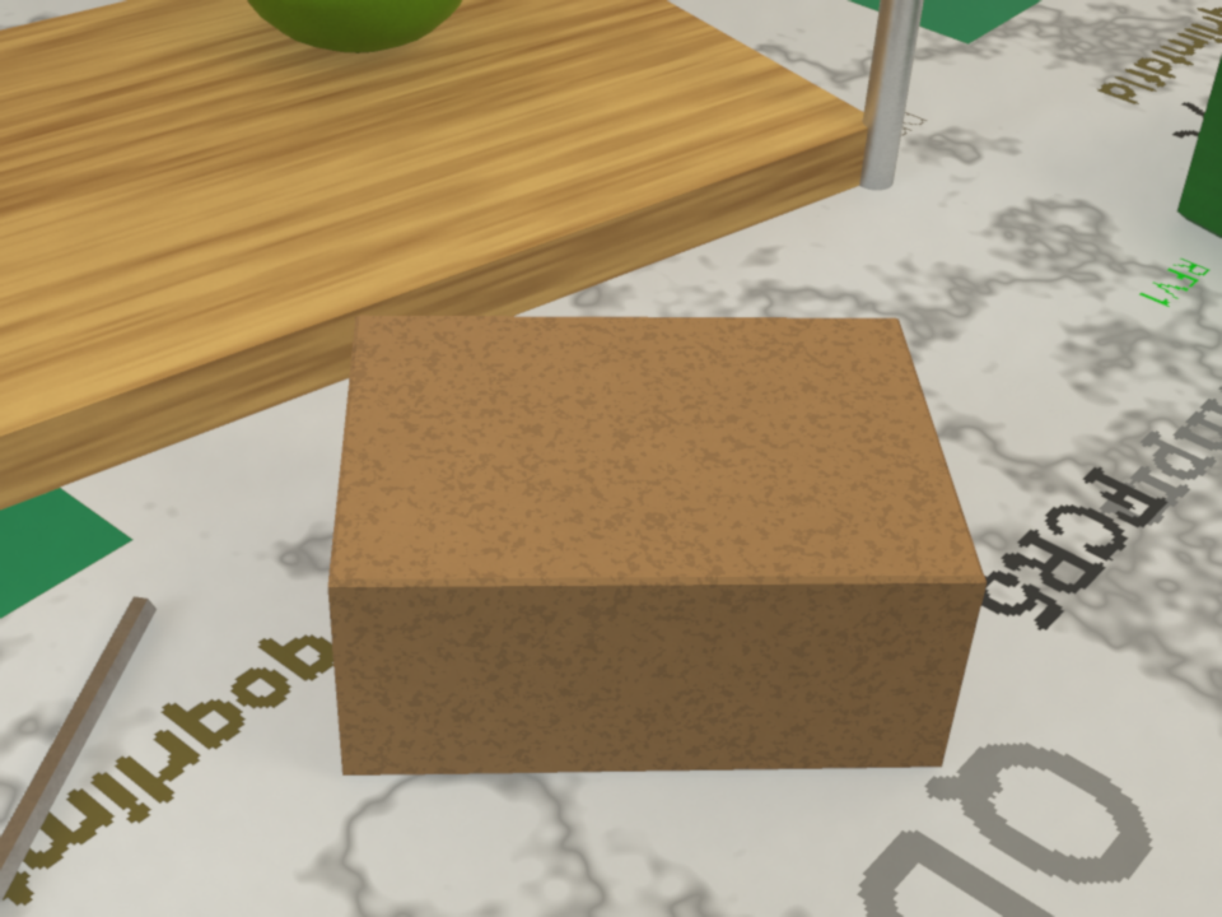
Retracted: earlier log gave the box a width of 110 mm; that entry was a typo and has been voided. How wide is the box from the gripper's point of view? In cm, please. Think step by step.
Depth ≈ 25.5 cm
Edge pixels: (332, 545), (974, 545)
Span in the image = 974 - 332 = 642 px
Focal length ≈ 1730 px
True span = depth × span in the image / focal length = 25.5 × 642 / 1730 = 9.5 cm
